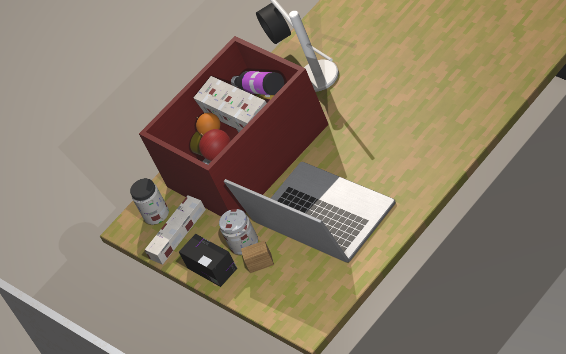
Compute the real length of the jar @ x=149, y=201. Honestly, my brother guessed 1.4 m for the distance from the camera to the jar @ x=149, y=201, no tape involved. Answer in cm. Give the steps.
Depth ≈ 480.0 cm
Opposite edges: (138, 180), (160, 222)
Span in the image = sqrt((160 - 138)^2 + (222 - 180)^2) = 47 px
Focal length ≈ 1850 px
Physical span = depth * span in the image / focal length = 480.0 * 47 / 1850 = 12.2 cm
